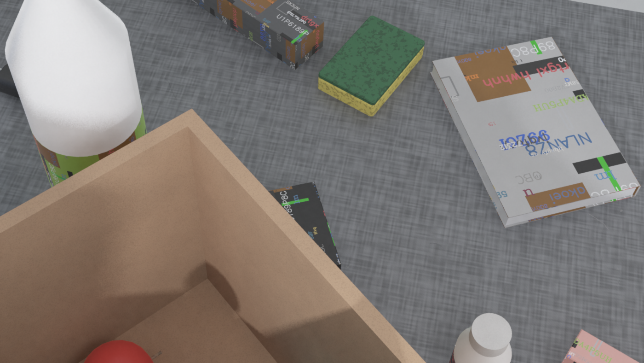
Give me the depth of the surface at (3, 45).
about 0.981 m

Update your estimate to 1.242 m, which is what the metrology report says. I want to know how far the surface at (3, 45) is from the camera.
1.242 m

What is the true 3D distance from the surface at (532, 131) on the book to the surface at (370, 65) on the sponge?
about 0.223 m

